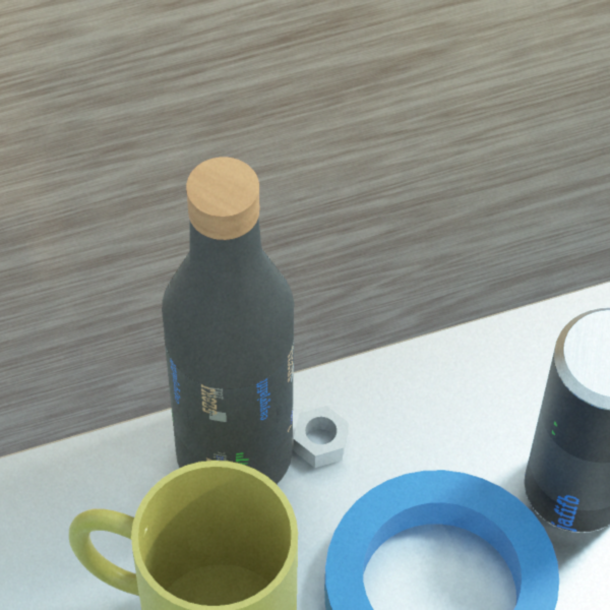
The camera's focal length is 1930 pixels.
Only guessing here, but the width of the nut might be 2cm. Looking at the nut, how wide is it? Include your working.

Depth ≈ 97.8 cm
Endpoints: (295, 431), (345, 441)
Span in pixels = √((345 − 295)² + (441 − 431)²) = 51 px
Actual span = depth × span in pixels / focal length = 97.8 × 51 / 1930 = 2.6 cm
